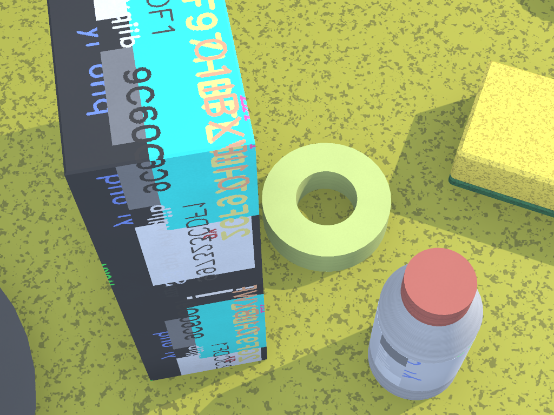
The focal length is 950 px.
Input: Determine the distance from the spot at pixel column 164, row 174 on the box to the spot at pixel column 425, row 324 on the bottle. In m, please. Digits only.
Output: 0.15
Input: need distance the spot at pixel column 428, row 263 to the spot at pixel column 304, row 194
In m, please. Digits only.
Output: 0.134
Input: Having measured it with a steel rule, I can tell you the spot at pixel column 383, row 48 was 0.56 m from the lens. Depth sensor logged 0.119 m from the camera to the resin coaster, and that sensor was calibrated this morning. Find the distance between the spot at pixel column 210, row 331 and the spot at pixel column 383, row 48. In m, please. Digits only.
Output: 0.223
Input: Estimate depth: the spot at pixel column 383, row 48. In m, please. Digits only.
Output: 0.56
